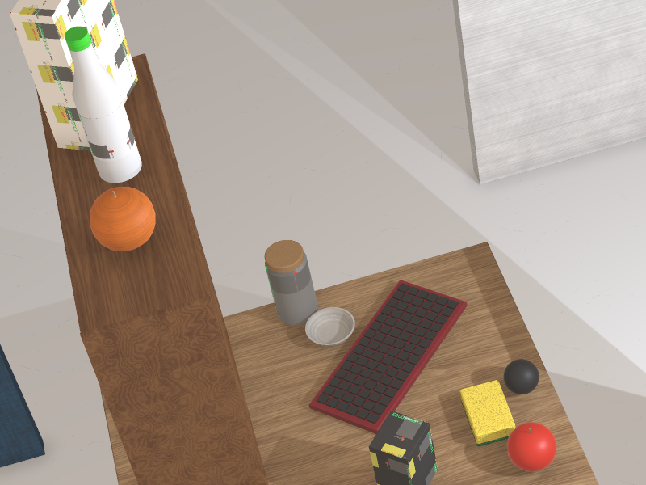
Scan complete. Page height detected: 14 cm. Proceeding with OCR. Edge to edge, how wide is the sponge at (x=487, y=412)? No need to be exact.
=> 7 cm
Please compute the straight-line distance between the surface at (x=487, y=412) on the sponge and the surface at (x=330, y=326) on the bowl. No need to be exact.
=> 35 cm
